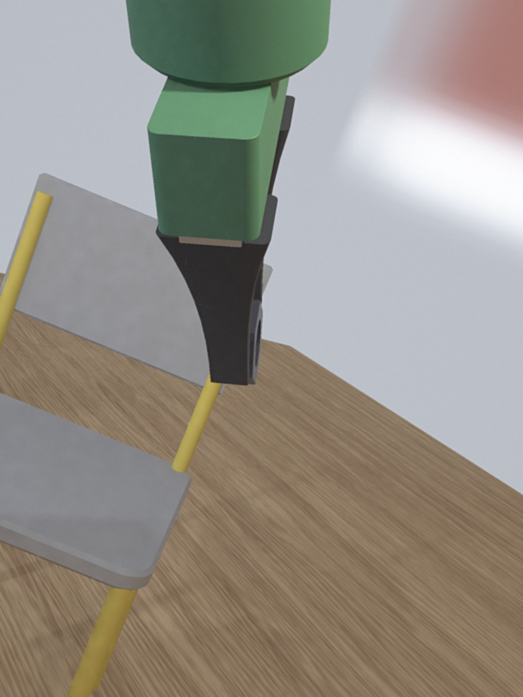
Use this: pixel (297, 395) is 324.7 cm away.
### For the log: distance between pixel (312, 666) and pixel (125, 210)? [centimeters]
Pixel (312, 666) and pixel (125, 210) are 85.5 cm apart.

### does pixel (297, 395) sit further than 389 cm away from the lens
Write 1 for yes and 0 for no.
0

